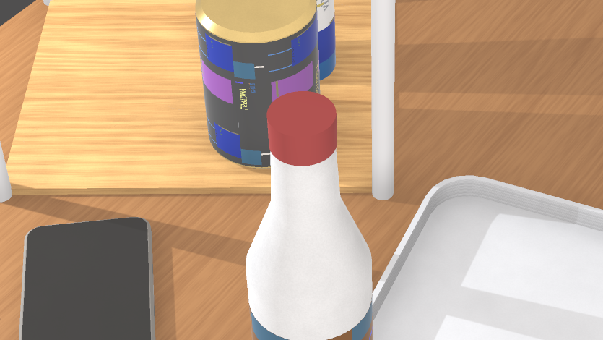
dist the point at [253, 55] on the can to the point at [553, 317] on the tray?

234 millimeters.

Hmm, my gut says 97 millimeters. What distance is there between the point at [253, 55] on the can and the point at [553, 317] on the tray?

234 millimeters.

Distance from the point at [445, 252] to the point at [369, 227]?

52 millimeters.

